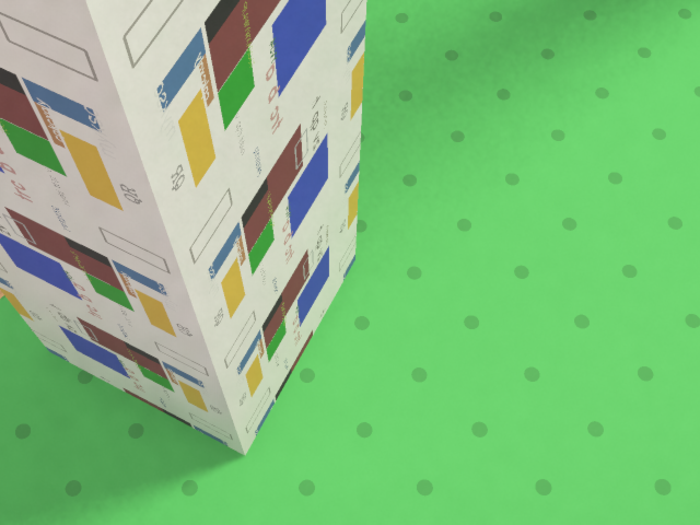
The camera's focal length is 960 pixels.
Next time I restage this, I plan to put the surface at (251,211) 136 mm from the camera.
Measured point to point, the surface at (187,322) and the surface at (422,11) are 212 mm apart.
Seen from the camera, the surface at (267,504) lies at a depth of 287 mm.
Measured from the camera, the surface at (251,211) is 193 mm away.
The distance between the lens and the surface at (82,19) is 109 mm.
